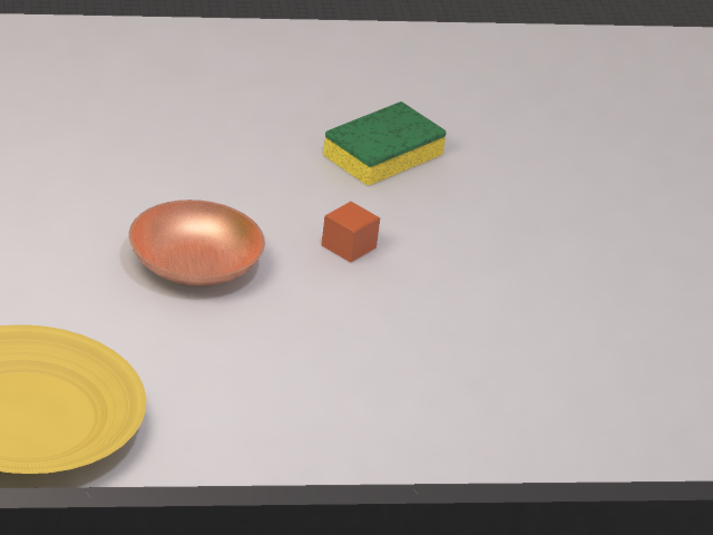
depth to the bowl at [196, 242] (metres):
2.33
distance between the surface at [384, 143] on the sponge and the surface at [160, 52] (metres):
0.26
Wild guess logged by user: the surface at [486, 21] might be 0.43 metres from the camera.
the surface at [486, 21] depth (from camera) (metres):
4.25
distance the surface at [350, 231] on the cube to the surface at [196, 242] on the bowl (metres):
0.13
